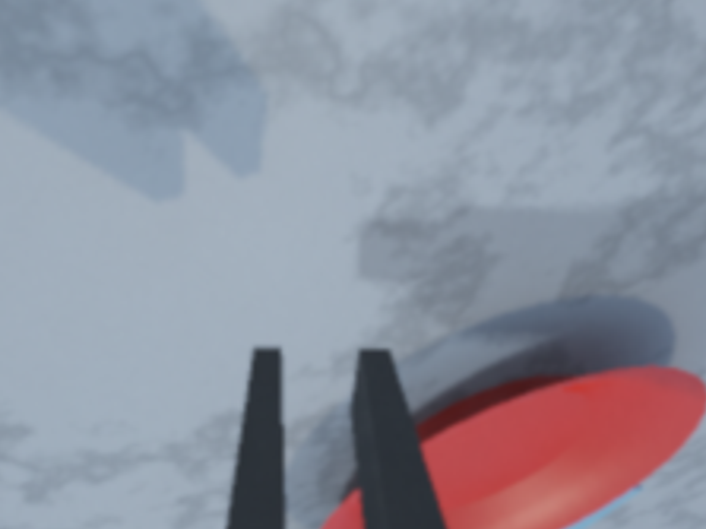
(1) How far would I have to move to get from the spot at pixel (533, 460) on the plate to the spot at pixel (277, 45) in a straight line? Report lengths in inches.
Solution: 8.5 in
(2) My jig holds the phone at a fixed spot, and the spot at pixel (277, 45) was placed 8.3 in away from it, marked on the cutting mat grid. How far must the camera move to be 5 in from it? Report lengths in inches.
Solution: 3.3 in
